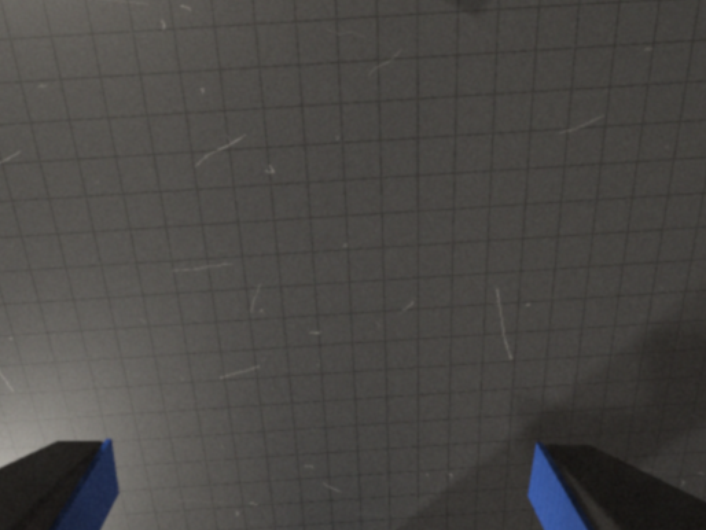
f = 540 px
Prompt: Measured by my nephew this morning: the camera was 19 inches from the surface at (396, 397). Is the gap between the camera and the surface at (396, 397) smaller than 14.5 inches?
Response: no

